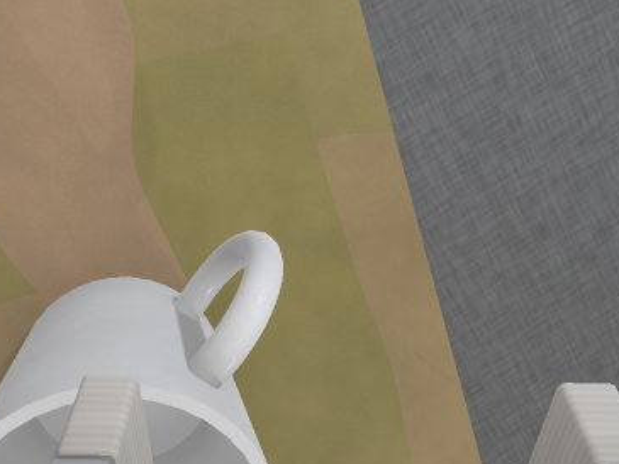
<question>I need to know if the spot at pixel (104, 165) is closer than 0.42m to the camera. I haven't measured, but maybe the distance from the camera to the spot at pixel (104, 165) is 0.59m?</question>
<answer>yes</answer>
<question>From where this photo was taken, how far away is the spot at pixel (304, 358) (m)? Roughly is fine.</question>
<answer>~0.25m</answer>
